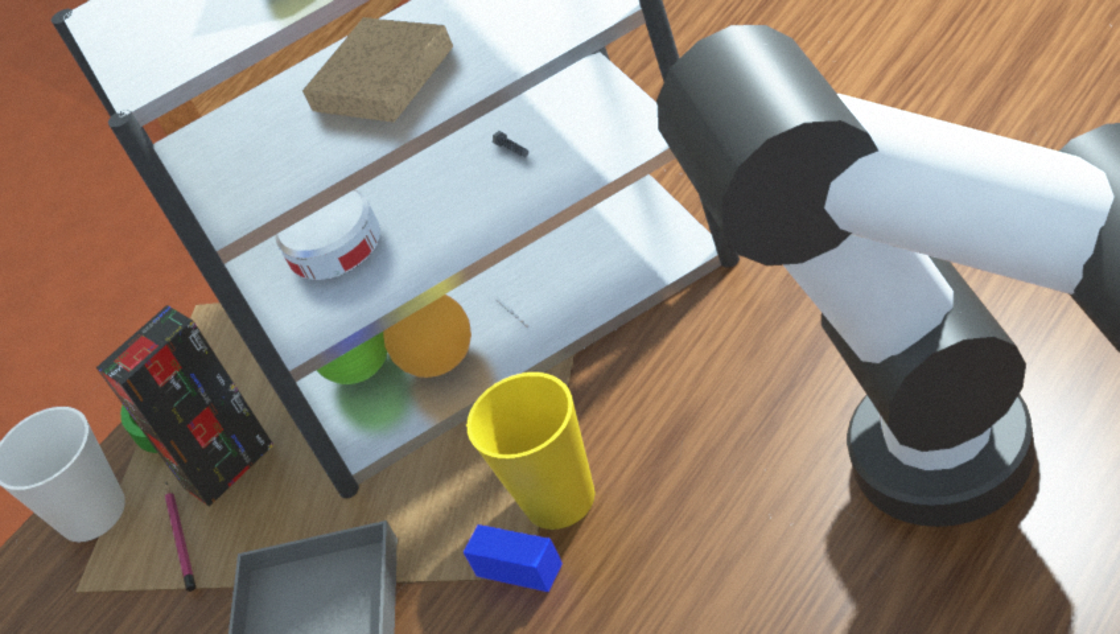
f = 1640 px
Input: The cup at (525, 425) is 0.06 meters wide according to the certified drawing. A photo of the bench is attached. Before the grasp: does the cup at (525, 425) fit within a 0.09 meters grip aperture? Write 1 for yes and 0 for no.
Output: 1
